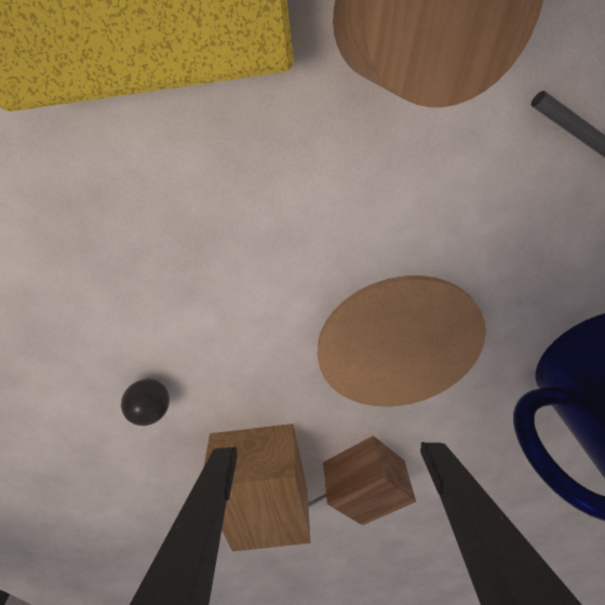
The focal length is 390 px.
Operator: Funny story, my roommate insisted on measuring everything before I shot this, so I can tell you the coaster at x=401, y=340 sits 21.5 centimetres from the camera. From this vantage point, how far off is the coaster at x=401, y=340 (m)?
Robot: 0.215 metres
